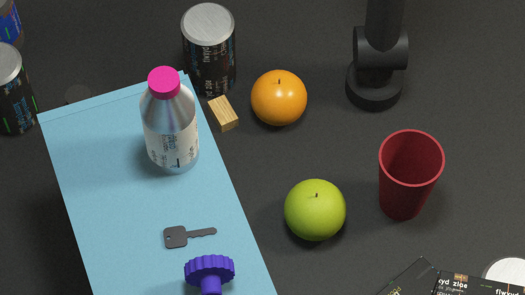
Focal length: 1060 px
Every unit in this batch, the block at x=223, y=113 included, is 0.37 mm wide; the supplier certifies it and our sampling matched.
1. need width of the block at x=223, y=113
That 0.37 mm doesn't fit this picture. I'd estimate 28 mm.
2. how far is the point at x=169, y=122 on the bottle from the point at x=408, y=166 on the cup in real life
385 mm
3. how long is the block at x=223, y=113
44 mm
